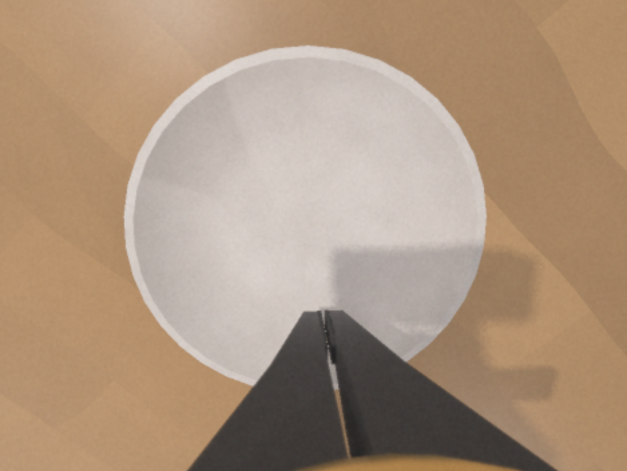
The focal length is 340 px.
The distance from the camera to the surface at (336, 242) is 0.138m.
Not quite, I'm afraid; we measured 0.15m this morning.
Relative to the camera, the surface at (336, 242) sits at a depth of 0.15m.
